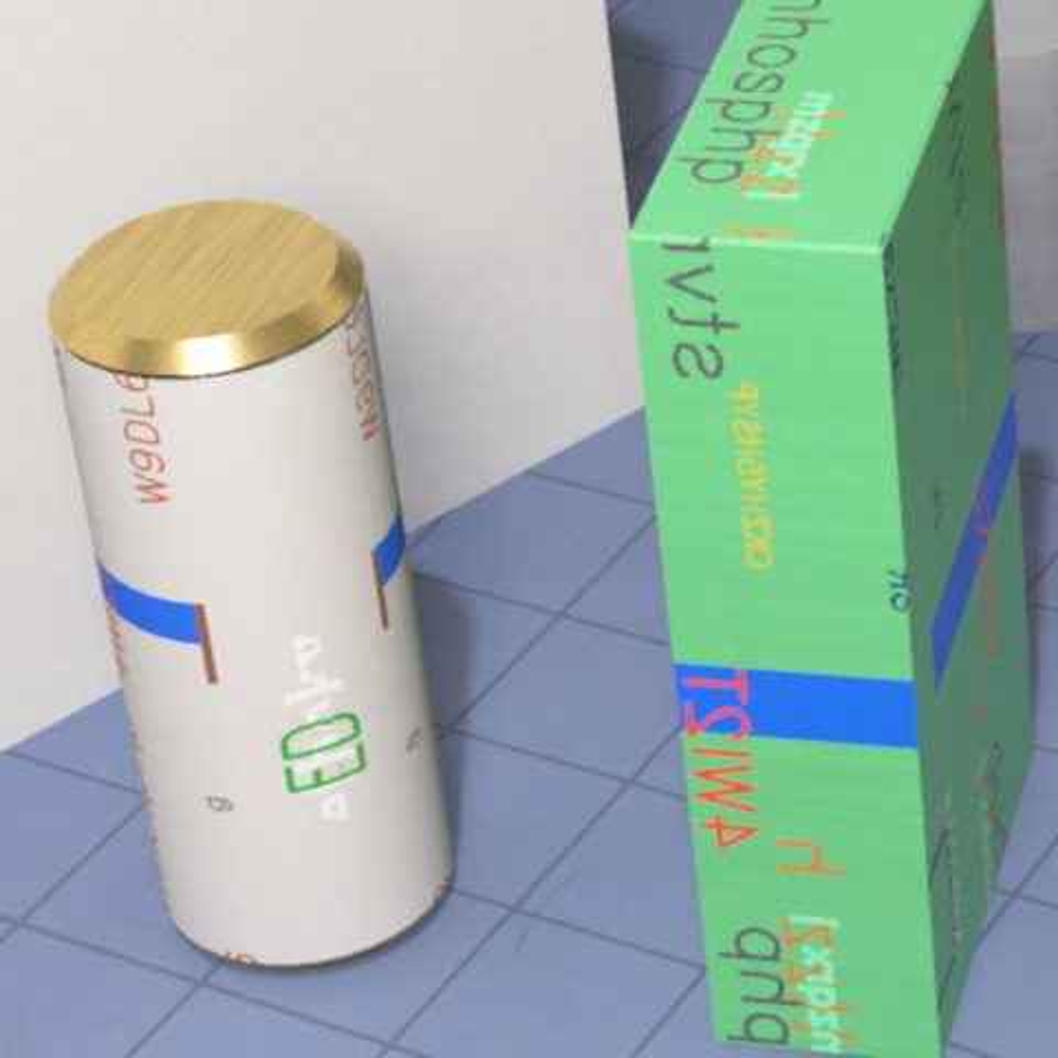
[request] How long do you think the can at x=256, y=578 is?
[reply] approx. 0.139 m
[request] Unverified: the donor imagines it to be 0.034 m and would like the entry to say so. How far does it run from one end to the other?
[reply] approx. 0.139 m
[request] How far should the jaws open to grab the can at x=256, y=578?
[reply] approx. 0.052 m
